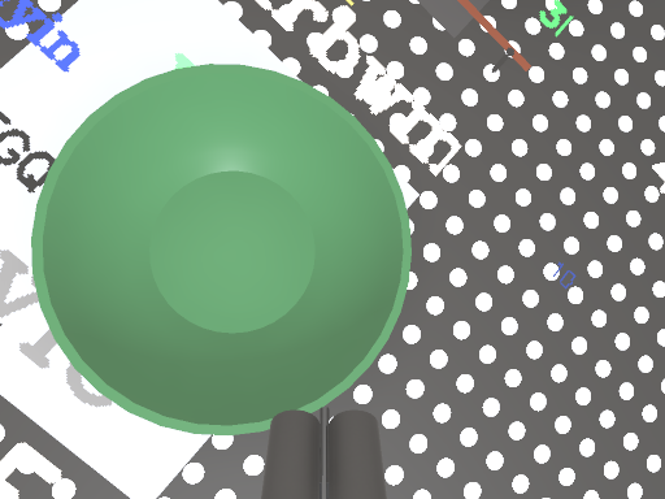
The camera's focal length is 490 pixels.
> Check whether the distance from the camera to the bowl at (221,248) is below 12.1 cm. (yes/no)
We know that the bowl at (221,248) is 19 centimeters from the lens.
No.
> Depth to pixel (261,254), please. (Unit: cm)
19.3 cm.
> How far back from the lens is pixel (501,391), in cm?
21.4 cm.
